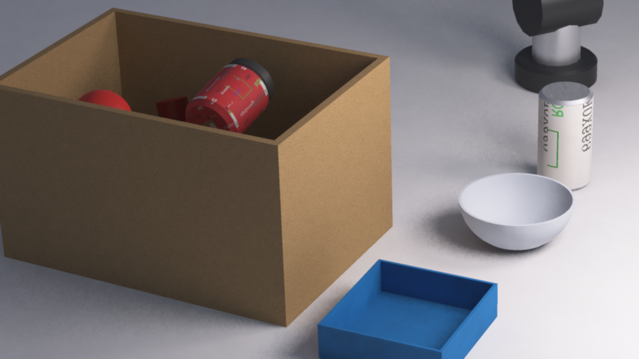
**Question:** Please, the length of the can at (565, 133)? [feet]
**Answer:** 0.4 feet

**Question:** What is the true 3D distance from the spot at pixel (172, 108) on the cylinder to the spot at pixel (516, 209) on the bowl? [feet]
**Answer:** 1.4 feet

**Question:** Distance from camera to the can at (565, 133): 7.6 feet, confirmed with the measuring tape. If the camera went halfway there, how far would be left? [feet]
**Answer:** 3.8 feet

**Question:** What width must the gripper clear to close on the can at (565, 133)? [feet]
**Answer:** 0.2 feet

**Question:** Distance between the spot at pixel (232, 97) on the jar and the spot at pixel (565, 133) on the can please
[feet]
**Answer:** 1.4 feet

